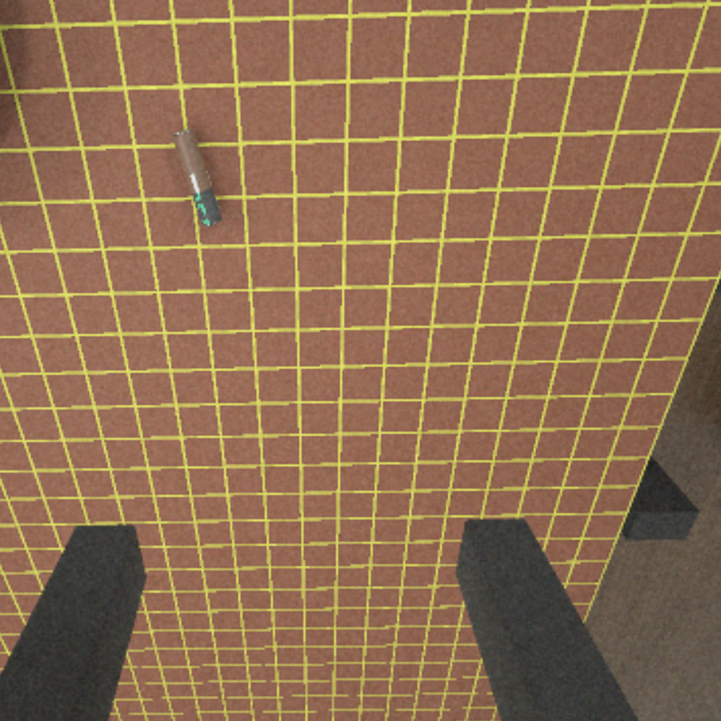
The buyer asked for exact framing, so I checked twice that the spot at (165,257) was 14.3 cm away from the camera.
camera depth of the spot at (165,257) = 14.3 cm.
